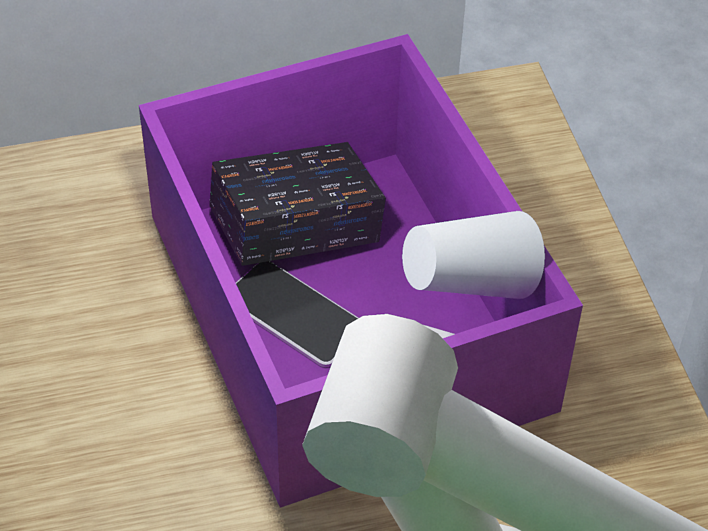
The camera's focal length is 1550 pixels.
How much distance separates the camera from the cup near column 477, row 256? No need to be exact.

1.4 meters.

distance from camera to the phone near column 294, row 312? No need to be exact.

1.6 meters.

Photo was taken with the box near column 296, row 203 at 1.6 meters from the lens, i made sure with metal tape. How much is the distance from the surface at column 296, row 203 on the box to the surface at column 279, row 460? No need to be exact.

0.3 meters.

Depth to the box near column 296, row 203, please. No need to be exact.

1.6 meters.

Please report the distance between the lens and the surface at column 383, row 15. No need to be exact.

2.2 meters.

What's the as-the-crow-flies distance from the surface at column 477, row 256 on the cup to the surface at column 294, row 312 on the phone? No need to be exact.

0.3 meters.

